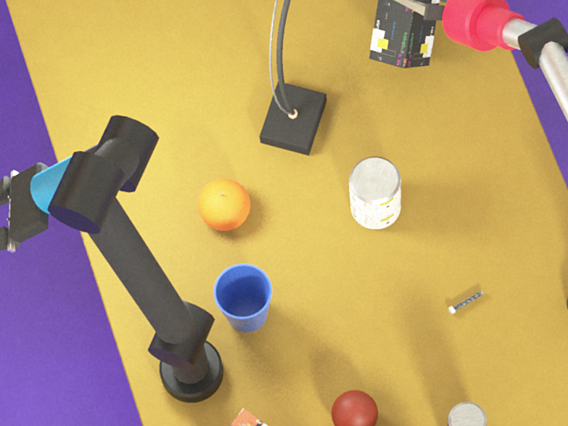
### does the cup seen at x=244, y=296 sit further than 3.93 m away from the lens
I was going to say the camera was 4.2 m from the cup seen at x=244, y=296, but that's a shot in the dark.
no

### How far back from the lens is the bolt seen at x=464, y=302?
around 3.31 m

